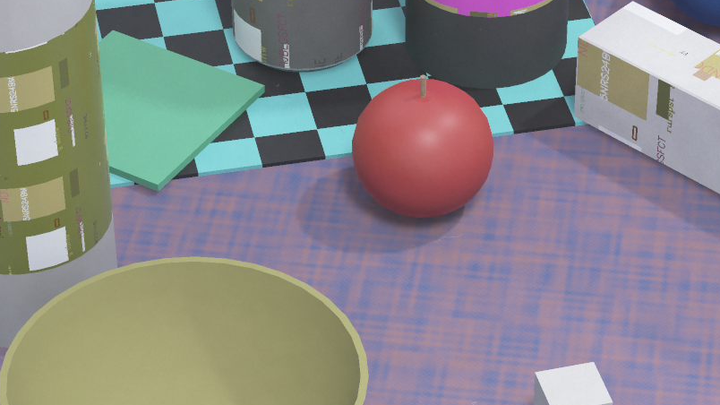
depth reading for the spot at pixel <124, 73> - 50 in
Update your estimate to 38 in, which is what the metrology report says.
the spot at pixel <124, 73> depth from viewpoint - 38 in
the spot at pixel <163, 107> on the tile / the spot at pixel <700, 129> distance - 7 in
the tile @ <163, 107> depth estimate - 37 in
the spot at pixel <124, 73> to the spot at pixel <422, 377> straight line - 7 in
